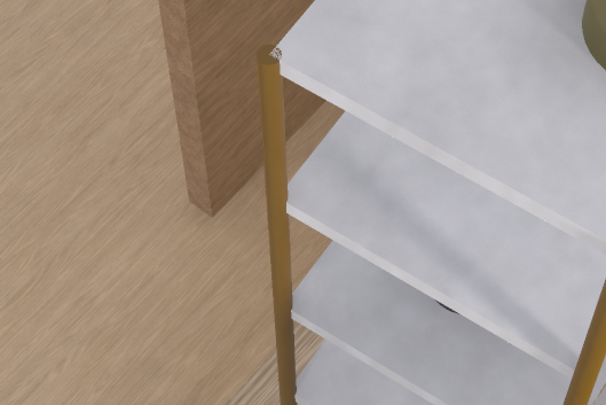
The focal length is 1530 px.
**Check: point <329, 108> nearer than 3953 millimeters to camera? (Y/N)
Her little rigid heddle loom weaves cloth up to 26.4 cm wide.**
Y

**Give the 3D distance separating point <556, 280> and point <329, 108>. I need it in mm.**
1832 millimeters

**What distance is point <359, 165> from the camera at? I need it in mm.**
1136 millimeters

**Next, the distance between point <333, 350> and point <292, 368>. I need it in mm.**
86 millimeters

